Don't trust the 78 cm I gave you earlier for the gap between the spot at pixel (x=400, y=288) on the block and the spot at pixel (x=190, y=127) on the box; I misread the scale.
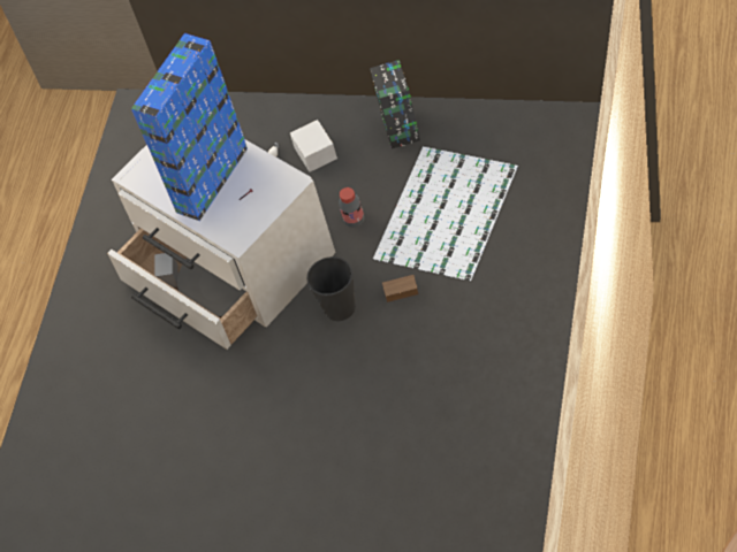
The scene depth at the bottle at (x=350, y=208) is 350 cm.
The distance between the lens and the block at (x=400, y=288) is 341 cm.
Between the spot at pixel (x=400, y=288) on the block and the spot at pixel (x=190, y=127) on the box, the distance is 55 cm.
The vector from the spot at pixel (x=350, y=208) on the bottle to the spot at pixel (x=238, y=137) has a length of 29 cm.
